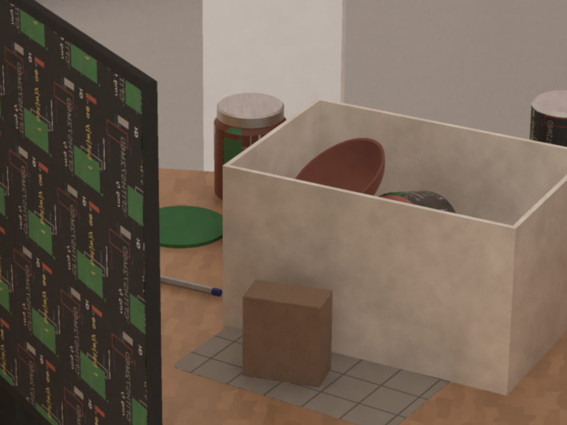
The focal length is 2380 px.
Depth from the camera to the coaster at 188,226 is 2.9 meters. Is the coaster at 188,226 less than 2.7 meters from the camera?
no

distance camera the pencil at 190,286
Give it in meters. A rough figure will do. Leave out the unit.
2.7

